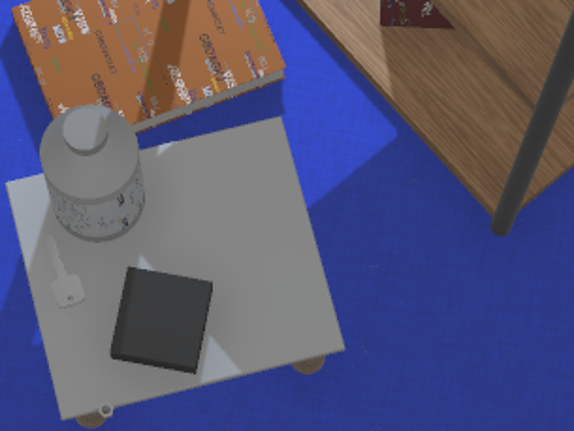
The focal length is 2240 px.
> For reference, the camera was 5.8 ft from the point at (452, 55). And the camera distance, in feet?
5.8 ft
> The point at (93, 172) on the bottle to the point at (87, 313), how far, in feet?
0.5 ft
